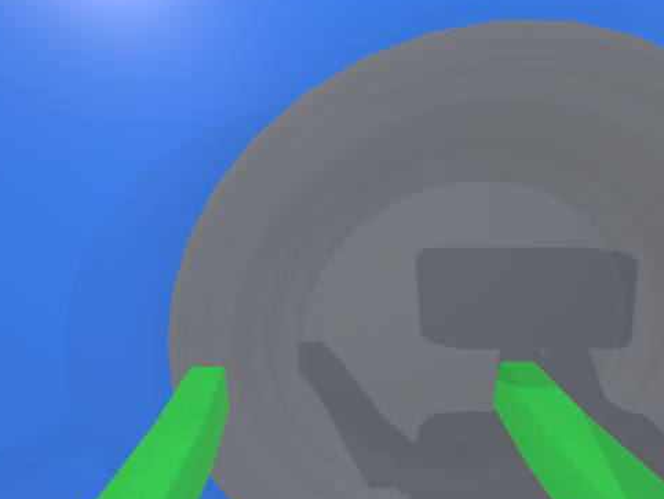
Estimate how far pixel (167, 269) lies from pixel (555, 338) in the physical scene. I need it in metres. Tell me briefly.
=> Roughly 0.156m in a straight line.
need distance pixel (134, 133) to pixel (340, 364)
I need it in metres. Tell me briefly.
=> Roughly 0.117m.
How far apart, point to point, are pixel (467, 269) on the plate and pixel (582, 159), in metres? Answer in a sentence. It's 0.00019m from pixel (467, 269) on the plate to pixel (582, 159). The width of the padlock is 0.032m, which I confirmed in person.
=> I think there's been a mix-up: it looks like 0.052m, not 0.00019m.
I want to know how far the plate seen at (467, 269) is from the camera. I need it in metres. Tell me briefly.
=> Around 0.159m.
